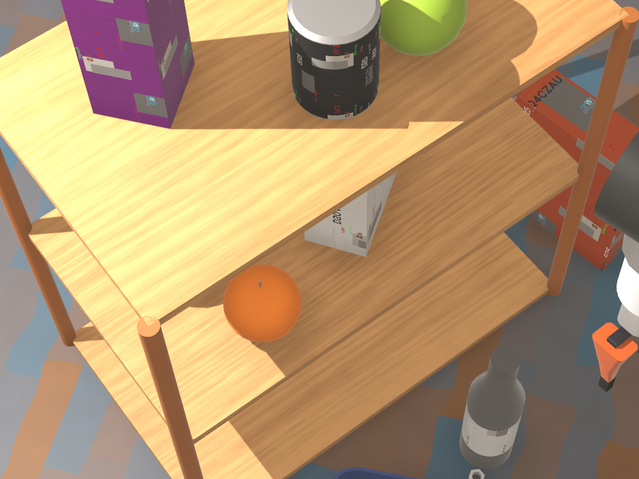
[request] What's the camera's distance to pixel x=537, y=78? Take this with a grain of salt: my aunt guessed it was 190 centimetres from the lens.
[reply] Along the camera's viewing axis, pixel x=537, y=78 is 116.5 centimetres out.
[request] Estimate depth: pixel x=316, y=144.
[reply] Pixel x=316, y=144 sits 112.6 centimetres from the camera.
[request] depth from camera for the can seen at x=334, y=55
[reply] The depth of the can seen at x=334, y=55 is 105.7 centimetres.
